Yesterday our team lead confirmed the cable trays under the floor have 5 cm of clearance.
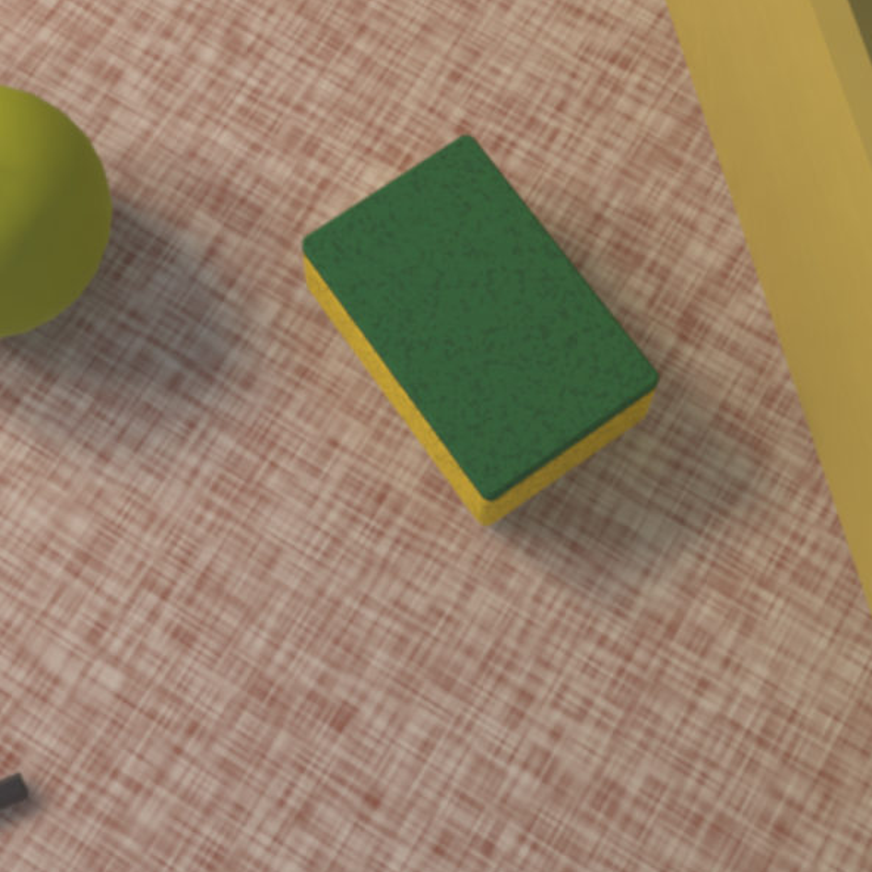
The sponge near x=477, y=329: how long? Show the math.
Distance ≈ 54.6 cm
Edge pixels: (380, 189), (579, 463)
Apparent size = sqrt((579 - 380)^2 + (463 - 189)^2) = 339 px
Focal length ≈ 2060 px
True size = distance * apparent size / focal length = 54.6 * 339 / 2060 = 9.0 cm
